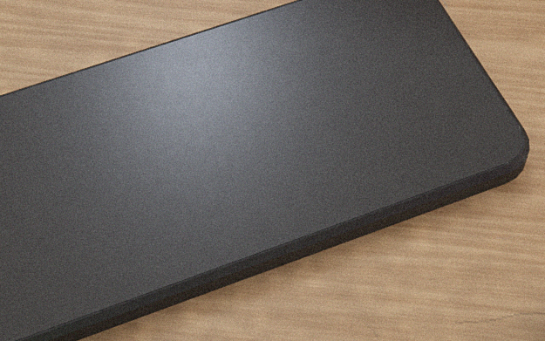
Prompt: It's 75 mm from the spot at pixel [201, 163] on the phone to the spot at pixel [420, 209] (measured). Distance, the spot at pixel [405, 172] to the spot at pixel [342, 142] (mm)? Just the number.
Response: 24

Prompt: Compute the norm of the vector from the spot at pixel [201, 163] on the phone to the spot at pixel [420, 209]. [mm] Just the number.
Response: 75

